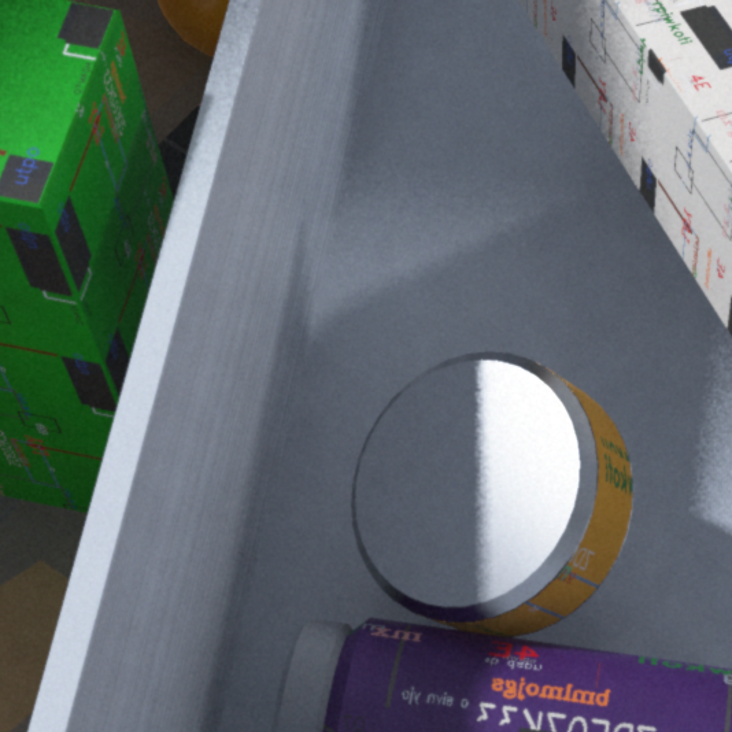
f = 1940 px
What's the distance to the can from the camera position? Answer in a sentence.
The z-distance from the camera to the can is 58 cm.

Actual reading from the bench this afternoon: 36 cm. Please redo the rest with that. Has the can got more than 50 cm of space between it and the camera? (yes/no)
No.

